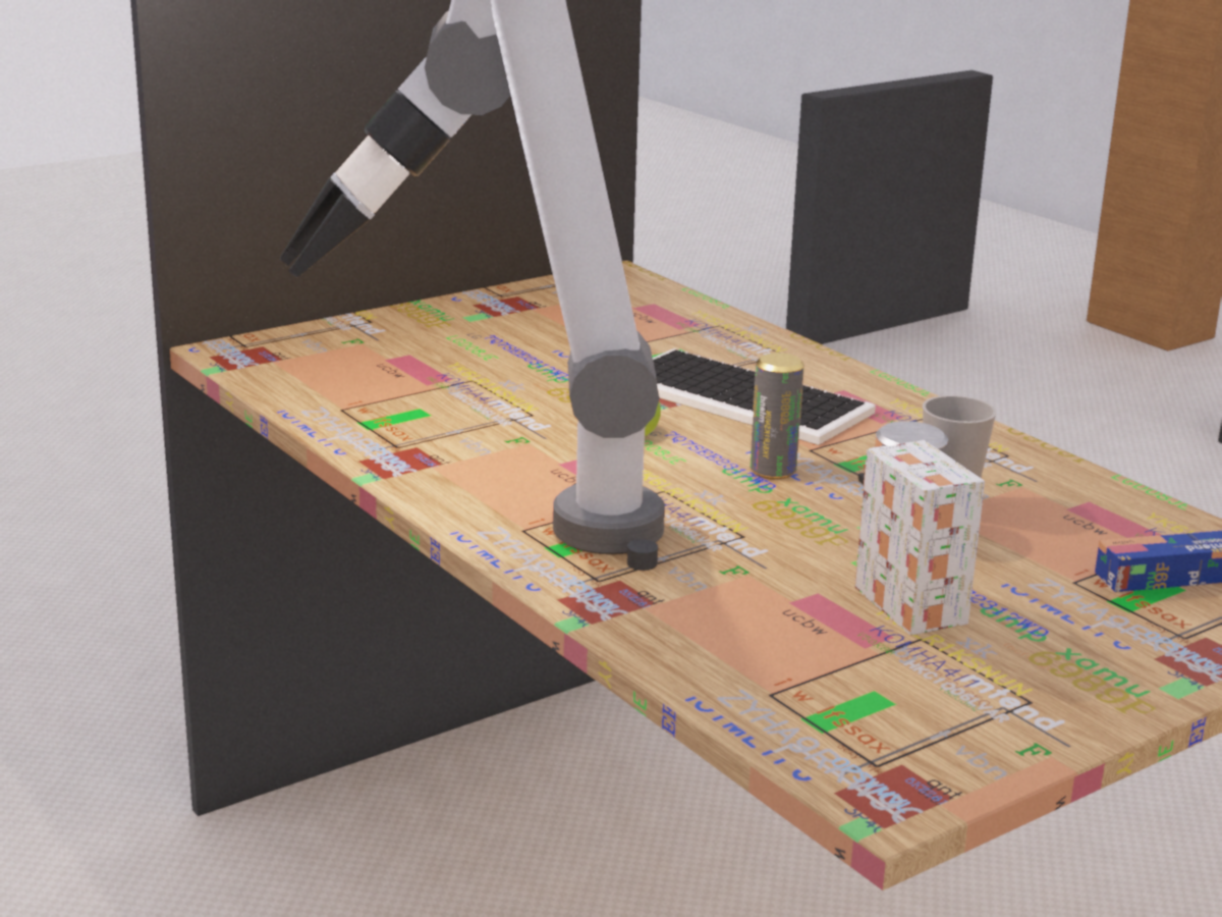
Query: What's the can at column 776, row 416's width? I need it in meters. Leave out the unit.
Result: 0.05
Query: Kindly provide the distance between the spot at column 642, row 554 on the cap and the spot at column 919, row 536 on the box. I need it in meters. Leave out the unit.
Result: 0.29
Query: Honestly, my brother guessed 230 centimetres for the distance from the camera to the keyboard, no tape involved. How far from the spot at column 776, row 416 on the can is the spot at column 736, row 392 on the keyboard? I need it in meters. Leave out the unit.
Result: 0.23
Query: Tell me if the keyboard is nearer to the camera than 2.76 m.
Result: Yes.
